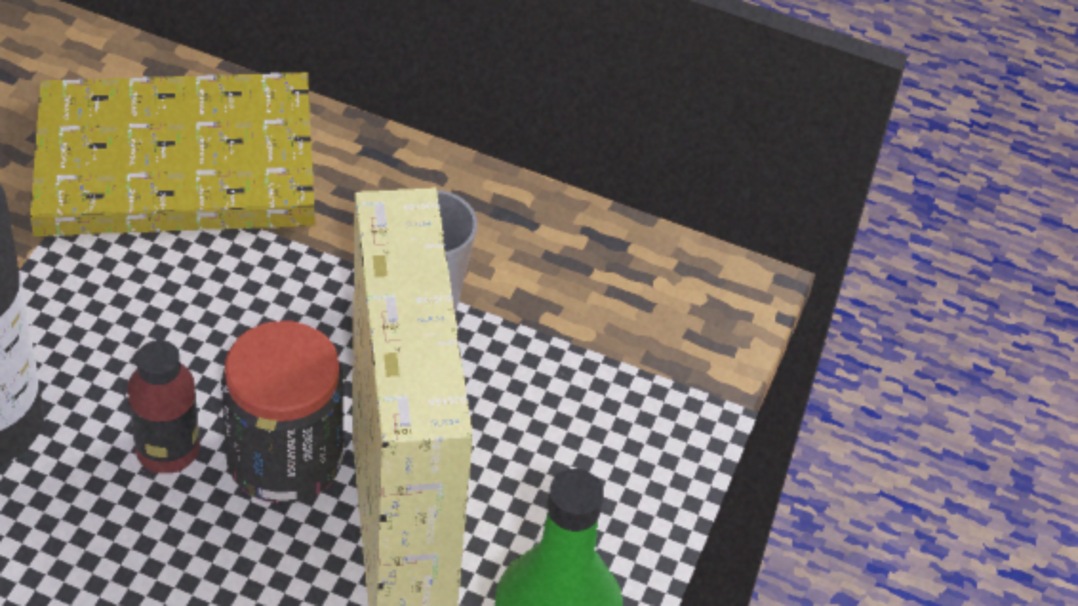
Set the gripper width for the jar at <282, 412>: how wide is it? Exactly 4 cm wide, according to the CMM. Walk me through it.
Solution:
True size = 4.0 cm (from the question)
There's nothing to calculate: the width is 4.0 cm.
